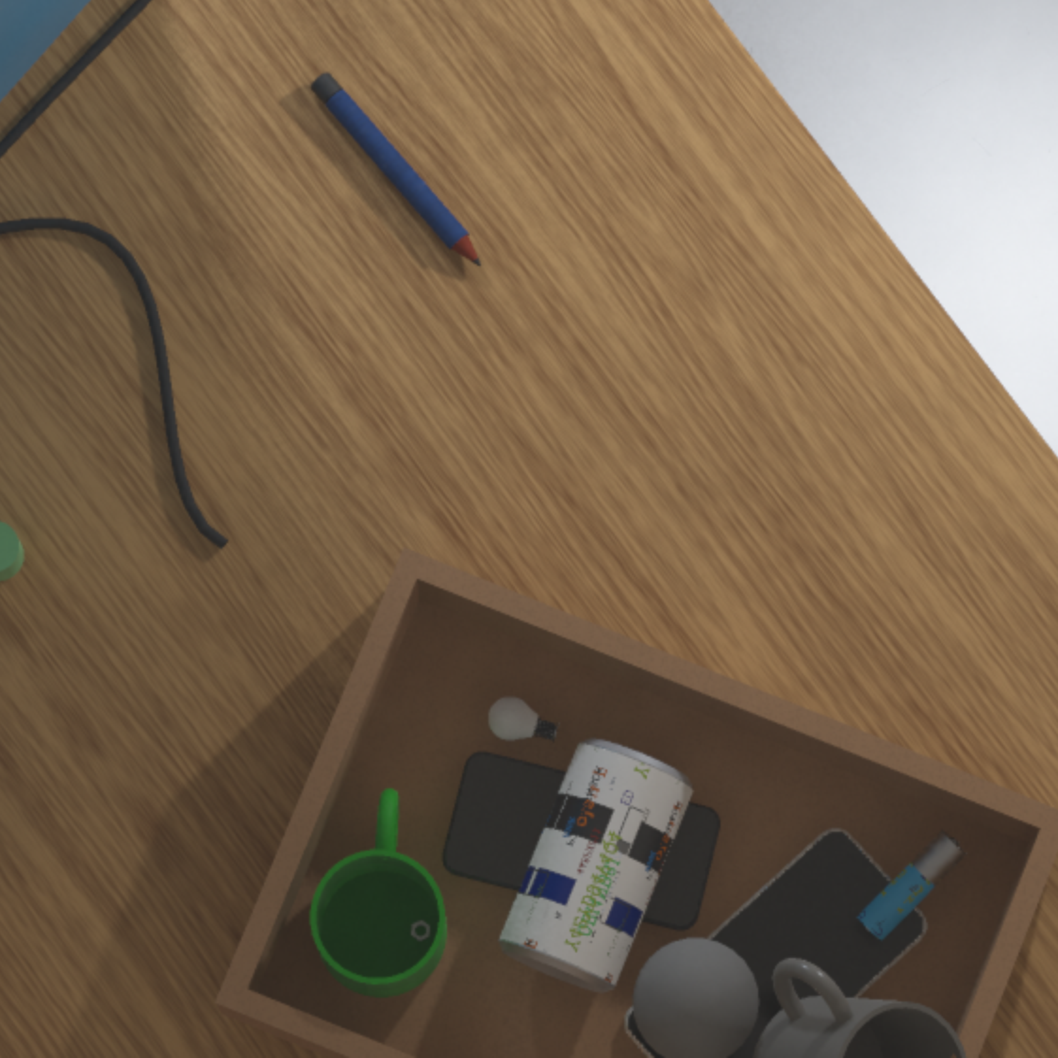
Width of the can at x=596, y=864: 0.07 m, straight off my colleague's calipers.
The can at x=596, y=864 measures 0.07 m across.
